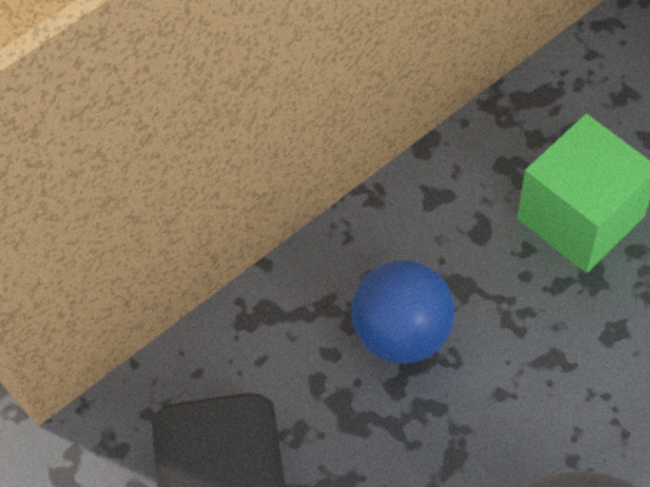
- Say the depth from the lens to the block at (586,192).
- Roughly 51.1 centimetres.
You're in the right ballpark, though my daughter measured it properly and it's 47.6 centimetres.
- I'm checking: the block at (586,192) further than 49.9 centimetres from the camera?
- no
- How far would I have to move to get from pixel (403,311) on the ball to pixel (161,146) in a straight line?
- 9.2 centimetres
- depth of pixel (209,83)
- That's 40.7 centimetres.
